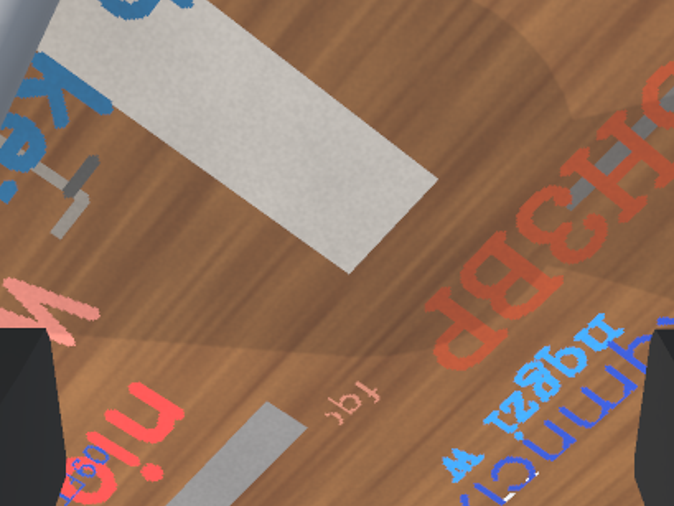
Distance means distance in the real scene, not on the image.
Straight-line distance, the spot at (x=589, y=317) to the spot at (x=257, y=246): 2 inches.
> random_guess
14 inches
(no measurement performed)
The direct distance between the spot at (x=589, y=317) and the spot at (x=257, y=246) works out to 2 inches.
